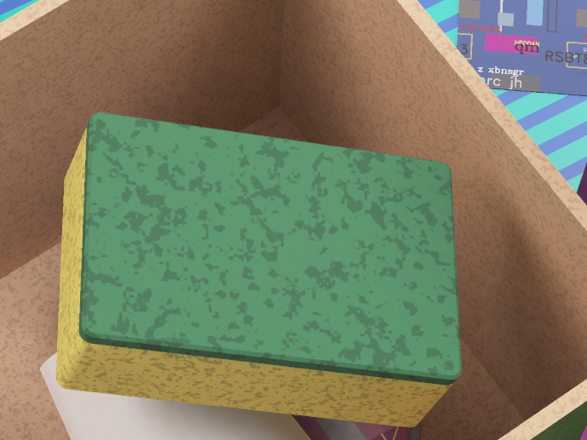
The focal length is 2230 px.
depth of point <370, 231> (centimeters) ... 66.7
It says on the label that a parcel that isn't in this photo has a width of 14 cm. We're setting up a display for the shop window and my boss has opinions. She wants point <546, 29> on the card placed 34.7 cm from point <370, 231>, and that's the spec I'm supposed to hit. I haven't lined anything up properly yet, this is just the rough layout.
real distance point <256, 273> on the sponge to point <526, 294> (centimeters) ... 12.7
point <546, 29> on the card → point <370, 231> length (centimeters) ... 24.3
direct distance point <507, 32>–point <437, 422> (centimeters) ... 16.7
